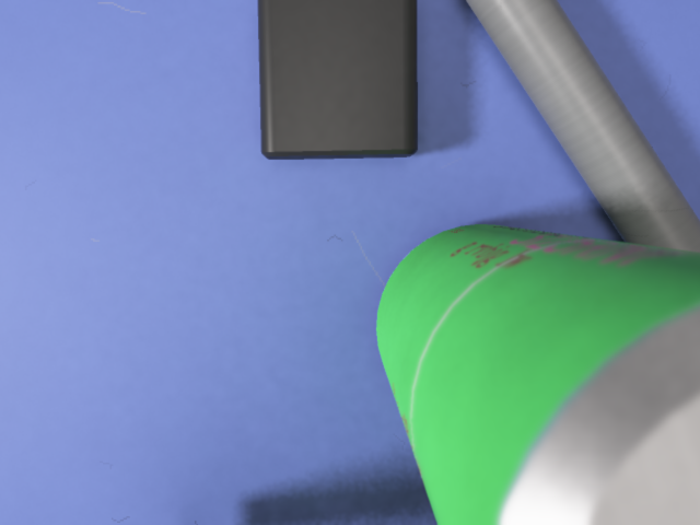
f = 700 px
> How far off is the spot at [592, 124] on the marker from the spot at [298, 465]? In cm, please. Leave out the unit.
11.5
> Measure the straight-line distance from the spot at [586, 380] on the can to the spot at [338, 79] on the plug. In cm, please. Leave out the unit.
12.2
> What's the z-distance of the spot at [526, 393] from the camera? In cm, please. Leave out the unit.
6.2
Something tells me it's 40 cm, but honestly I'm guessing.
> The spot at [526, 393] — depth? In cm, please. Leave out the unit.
6.2
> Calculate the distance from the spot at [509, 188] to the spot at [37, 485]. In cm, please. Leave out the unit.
15
